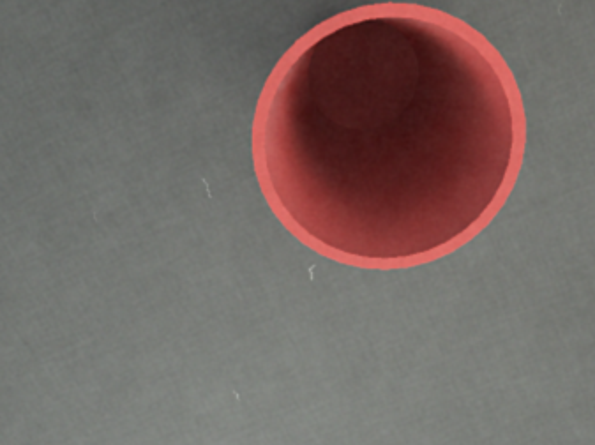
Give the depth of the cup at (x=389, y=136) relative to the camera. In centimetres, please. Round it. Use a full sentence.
Measured from the camera, the cup at (x=389, y=136) is 28 centimeters away.
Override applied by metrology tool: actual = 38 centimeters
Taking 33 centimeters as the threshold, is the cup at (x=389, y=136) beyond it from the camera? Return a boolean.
true
